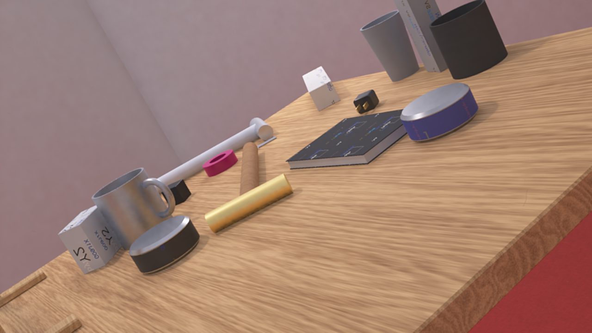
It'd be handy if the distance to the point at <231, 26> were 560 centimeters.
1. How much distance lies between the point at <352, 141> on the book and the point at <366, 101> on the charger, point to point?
Just about 17 centimeters.
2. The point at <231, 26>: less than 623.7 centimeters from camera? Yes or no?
Yes.
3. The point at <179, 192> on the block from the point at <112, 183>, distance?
Close to 10.7 centimeters.
